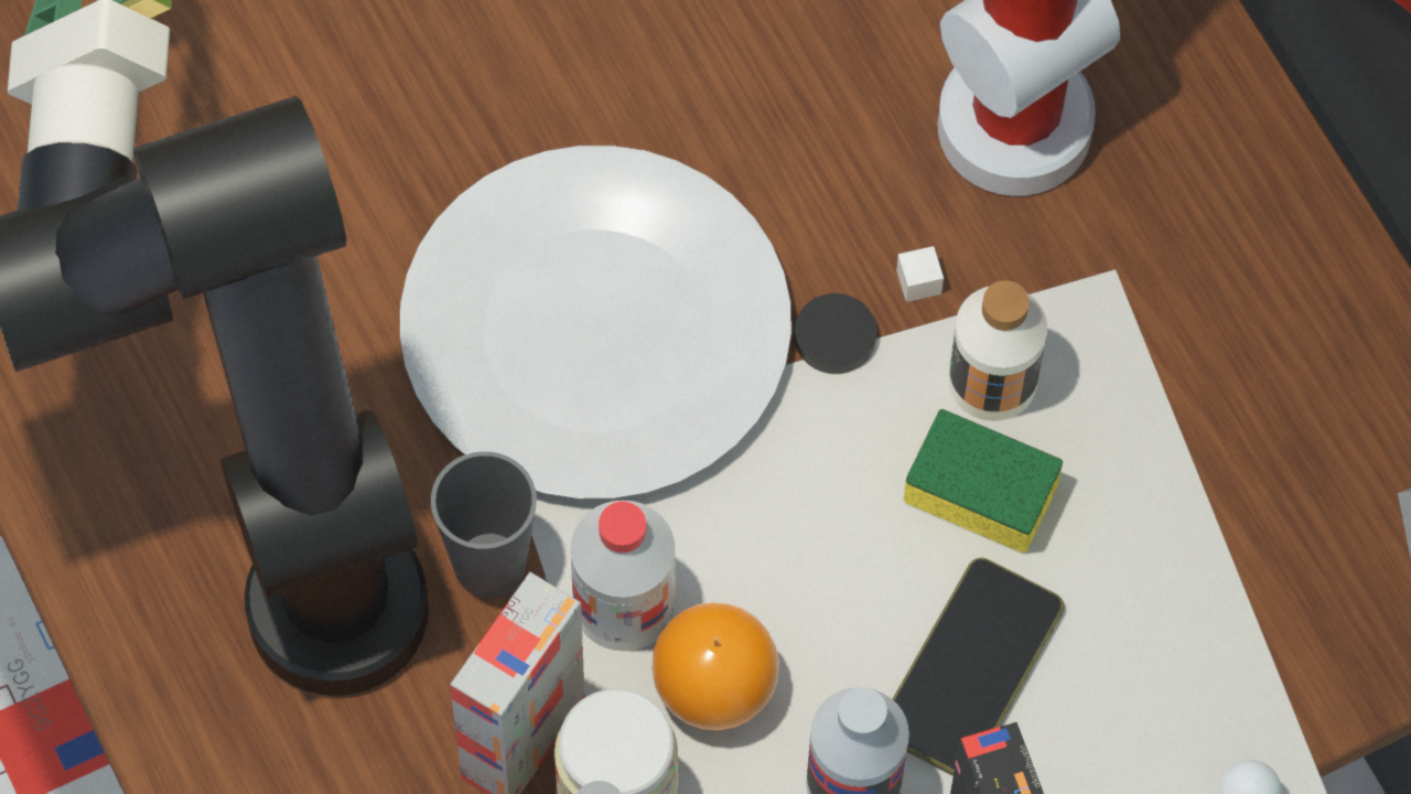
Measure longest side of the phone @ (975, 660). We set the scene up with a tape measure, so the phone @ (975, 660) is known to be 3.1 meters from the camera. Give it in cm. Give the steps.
Depth ≈ 310.0 cm (your figure)
Edges: (919, 758), (1023, 577)
Span in the image = sqrt((1023 - 919)^2 + (758 - 577)^2) = 209 px
Focal length ≈ 4320 px
Actual span = depth * span in the image / focal length = 310.0 * 209 / 4320 = 15.0 cm
